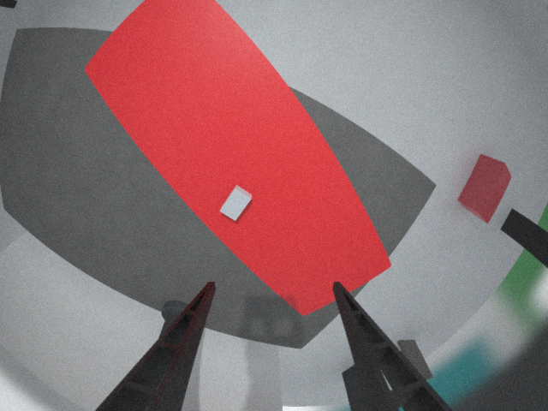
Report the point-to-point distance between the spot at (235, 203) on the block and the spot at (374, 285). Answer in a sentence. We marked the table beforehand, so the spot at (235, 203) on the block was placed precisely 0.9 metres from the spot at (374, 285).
I get 0.9 metres.

